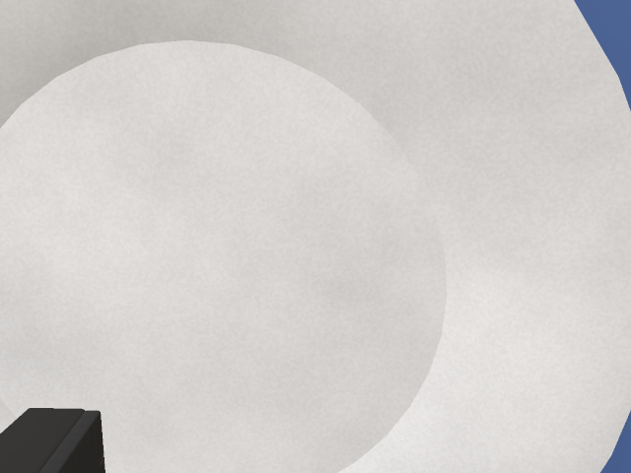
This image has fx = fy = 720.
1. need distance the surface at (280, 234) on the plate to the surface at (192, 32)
1.8 inches.
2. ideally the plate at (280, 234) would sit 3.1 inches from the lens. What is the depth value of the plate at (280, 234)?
6.1 inches.
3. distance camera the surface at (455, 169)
5.7 inches.
